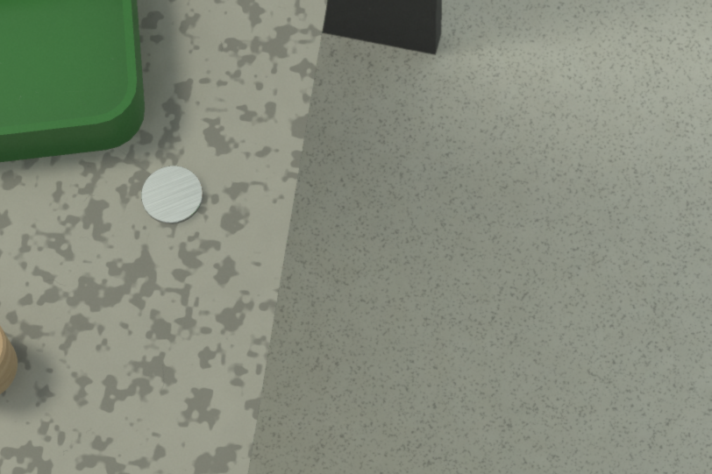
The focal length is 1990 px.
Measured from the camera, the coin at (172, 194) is 78 centimeters away.
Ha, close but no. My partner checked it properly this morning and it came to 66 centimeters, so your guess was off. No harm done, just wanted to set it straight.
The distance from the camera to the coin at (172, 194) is 66 centimeters.
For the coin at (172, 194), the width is 2 centimeters.
